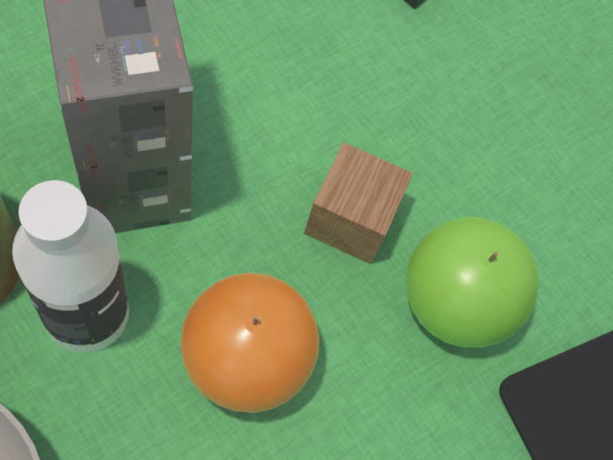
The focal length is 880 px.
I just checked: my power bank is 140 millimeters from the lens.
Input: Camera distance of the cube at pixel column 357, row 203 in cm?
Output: Roughly 53.3 cm.
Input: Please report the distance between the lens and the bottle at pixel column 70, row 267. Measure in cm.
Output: Roughly 41.7 cm.
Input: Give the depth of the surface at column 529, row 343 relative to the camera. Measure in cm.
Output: Roughly 56.2 cm.
